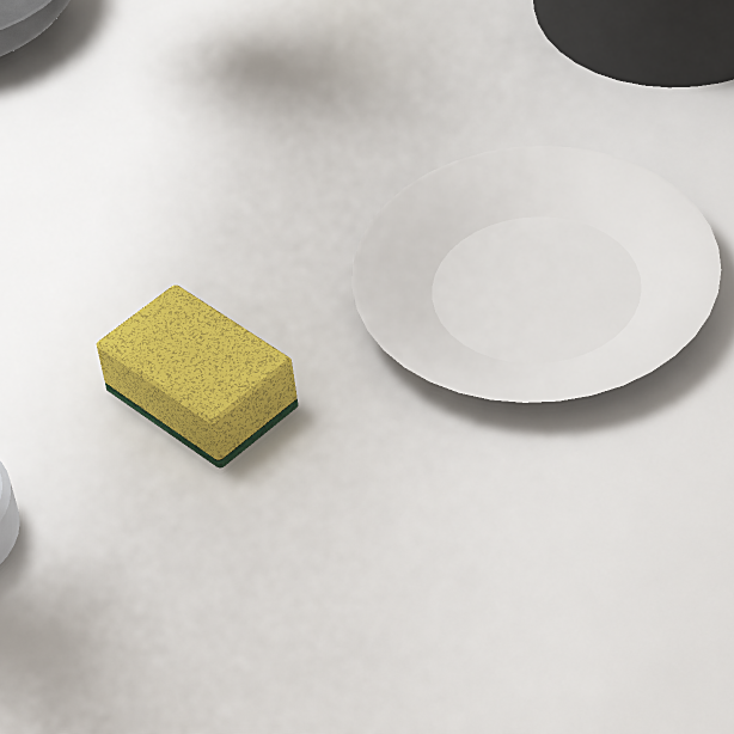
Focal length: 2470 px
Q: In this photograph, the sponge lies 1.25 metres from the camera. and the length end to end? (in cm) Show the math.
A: Depth = 125.0 cm (your figure)
Endpoints: (123, 321), (273, 426)
Span in pixels = √((273 - 123)² + (426 - 321)²) = 183 px
True span = depth · span in pixels / focal length = 125.0 · 183 / 2470 = 9.3 cm
